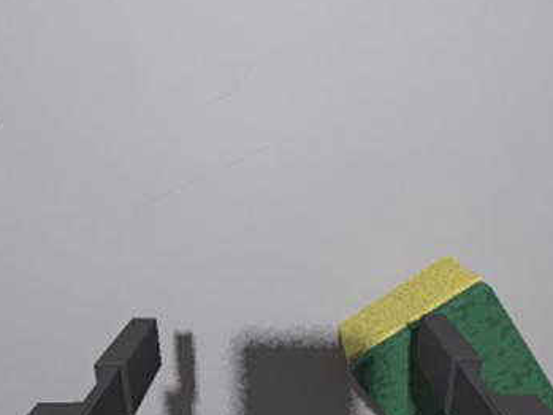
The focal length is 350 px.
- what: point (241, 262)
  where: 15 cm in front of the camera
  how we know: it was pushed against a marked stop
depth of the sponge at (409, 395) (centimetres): 13
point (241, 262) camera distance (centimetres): 15
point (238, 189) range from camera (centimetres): 14
